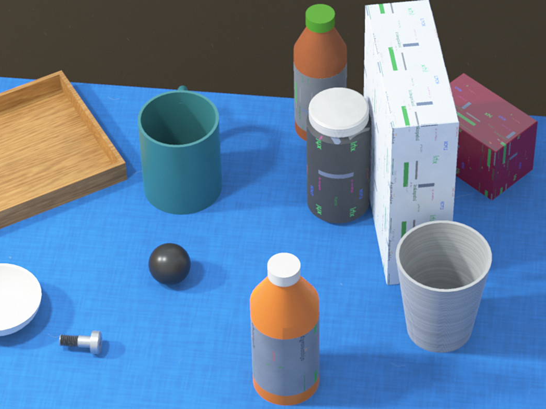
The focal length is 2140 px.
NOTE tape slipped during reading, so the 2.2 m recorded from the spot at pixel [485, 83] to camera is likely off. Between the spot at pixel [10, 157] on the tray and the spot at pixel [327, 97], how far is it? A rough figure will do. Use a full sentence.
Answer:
The segment joining the spot at pixel [10, 157] on the tray and the spot at pixel [327, 97] has a length of 0.4 m.
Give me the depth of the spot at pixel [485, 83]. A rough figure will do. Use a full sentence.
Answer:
The camera sees the spot at pixel [485, 83] at a depth of 2.8 m.
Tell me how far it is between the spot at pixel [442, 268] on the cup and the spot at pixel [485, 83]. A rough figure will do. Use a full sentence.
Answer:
Measured point to point, the spot at pixel [442, 268] on the cup and the spot at pixel [485, 83] are 0.7 m apart.
